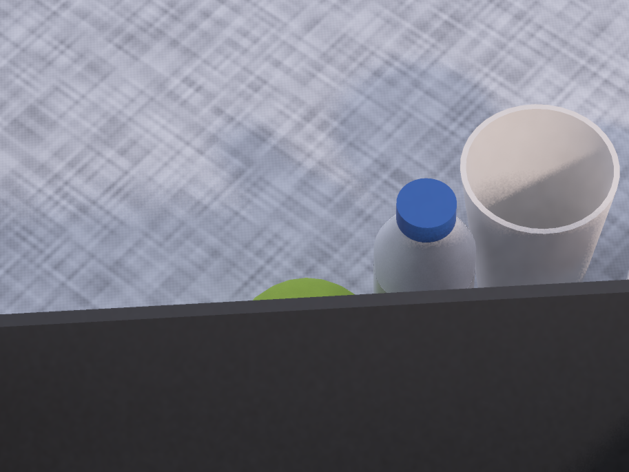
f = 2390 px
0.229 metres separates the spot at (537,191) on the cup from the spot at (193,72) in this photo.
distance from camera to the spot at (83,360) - 1.074 metres
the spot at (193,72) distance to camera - 1.402 metres
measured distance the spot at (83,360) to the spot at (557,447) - 0.245 metres
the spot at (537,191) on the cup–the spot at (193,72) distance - 0.229 metres
